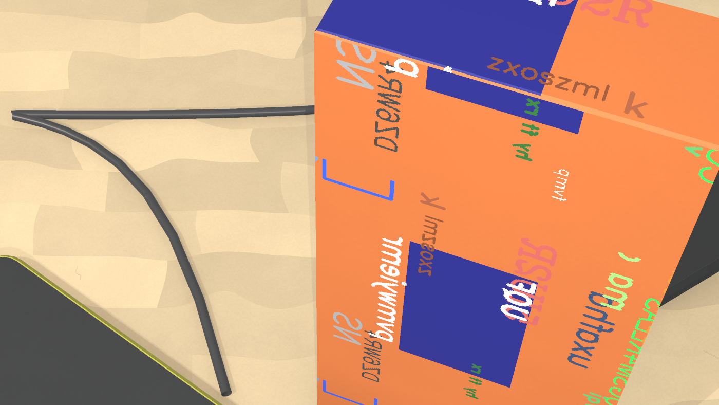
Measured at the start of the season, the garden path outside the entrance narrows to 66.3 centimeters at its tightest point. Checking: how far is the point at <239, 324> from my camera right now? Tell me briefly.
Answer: Somewhere near 40.8 centimeters.
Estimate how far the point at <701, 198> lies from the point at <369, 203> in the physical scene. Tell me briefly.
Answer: About 8.1 centimeters.
